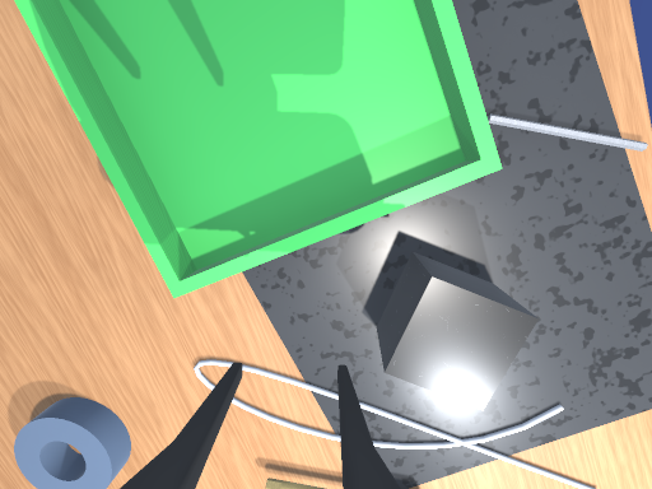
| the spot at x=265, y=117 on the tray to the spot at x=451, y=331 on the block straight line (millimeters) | 140 |
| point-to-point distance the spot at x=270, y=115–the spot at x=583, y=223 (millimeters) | 177 |
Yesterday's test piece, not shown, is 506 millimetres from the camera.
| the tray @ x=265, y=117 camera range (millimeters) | 168 |
